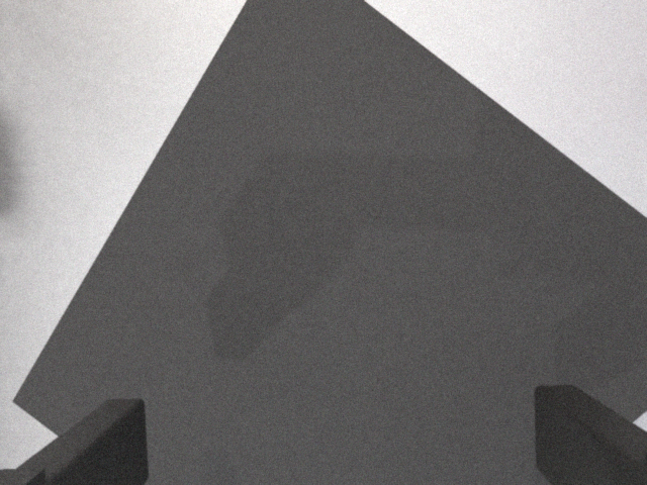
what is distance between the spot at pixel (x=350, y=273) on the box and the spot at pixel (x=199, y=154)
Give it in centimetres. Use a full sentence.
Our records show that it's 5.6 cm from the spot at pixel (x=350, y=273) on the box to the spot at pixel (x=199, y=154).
From the spot at pixel (x=350, y=273) on the box to the spot at pixel (x=199, y=154) it is 5.6 cm.
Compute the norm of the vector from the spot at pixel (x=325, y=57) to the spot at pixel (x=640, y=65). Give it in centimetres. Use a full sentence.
The Euclidean distance from the spot at pixel (x=325, y=57) to the spot at pixel (x=640, y=65) measures 9.1 cm.
